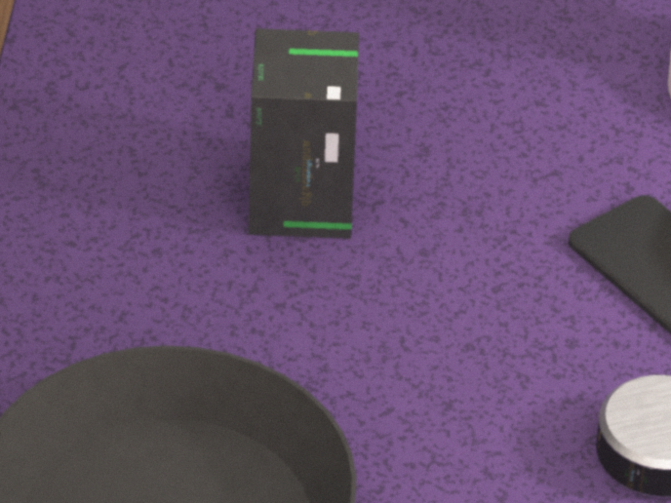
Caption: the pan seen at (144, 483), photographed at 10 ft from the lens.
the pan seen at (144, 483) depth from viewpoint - 10 ft
